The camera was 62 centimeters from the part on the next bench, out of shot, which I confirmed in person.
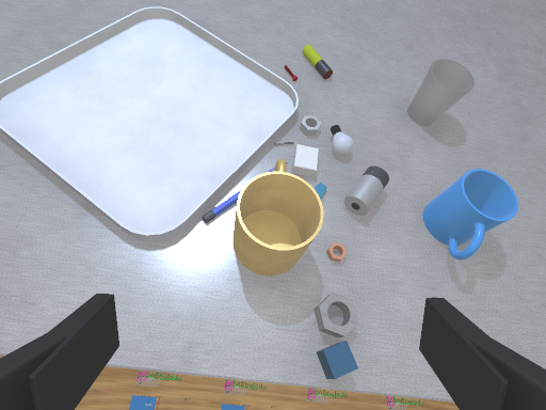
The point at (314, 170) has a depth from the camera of 42 centimeters.
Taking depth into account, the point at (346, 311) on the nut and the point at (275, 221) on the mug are 13 centimeters apart.
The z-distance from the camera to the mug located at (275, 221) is 39 centimeters.
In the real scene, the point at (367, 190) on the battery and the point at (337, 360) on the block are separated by 20 centimeters, point to point.
